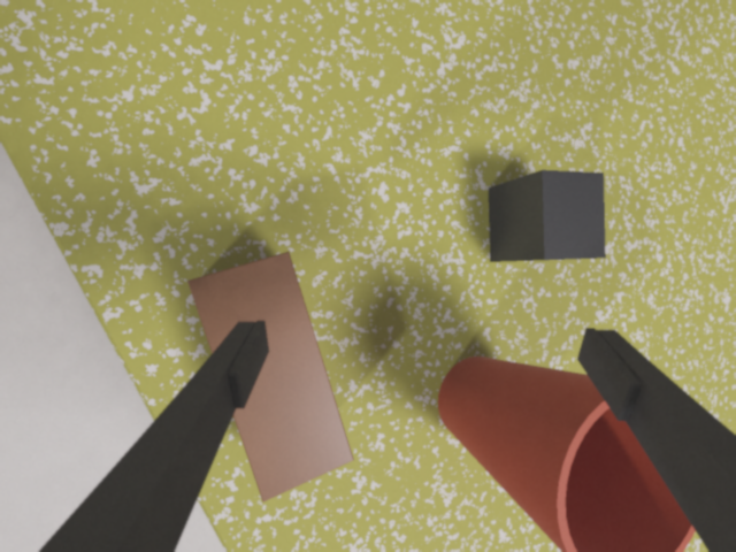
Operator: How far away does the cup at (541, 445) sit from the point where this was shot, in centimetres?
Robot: About 13.3 cm.
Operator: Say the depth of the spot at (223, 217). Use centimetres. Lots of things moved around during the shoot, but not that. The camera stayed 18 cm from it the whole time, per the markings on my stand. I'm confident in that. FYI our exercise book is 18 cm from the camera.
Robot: Based on your figure, 18 cm.
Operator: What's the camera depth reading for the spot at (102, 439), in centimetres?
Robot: That's 95.3 cm.
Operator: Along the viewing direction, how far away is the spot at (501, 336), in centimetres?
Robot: 22.5 cm from the camera.
